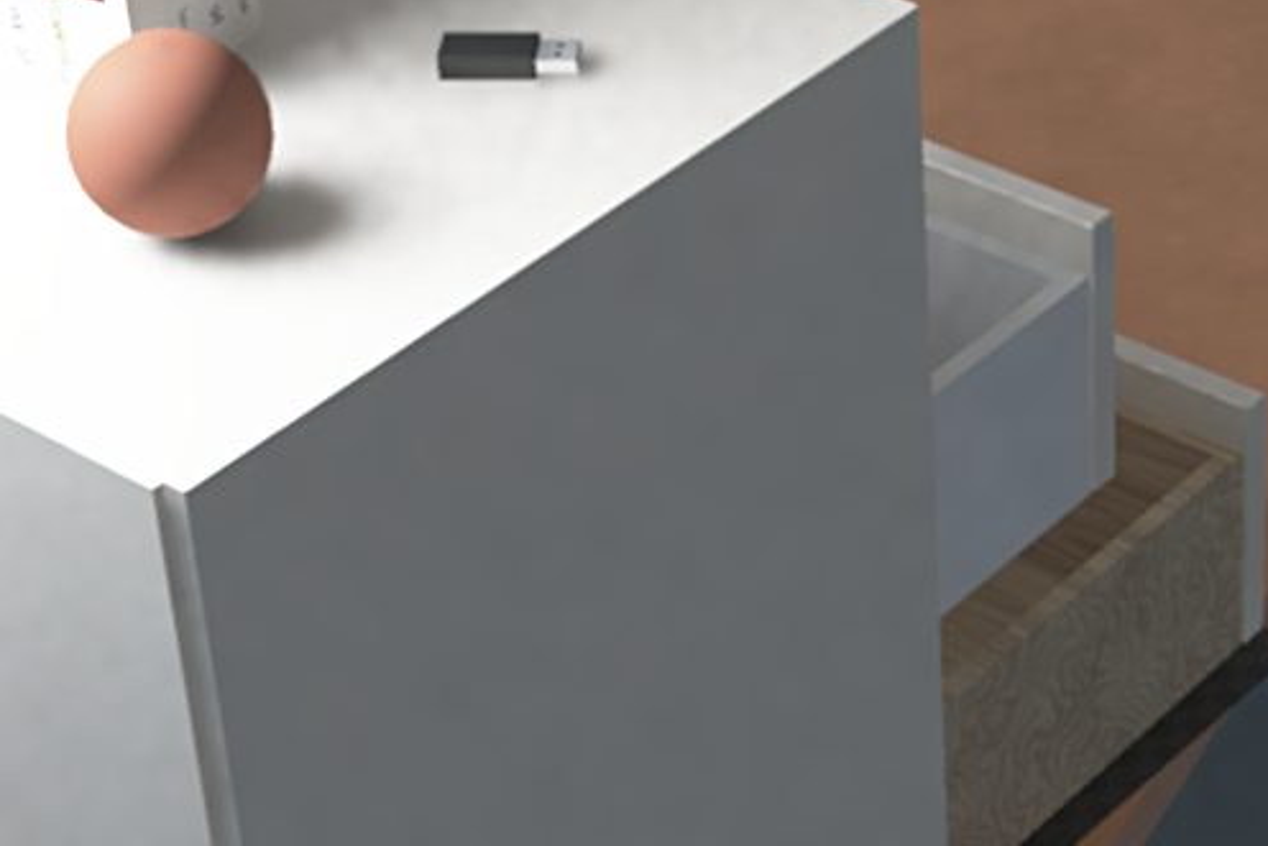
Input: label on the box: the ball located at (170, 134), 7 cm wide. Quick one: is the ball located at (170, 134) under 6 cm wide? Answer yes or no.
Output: no
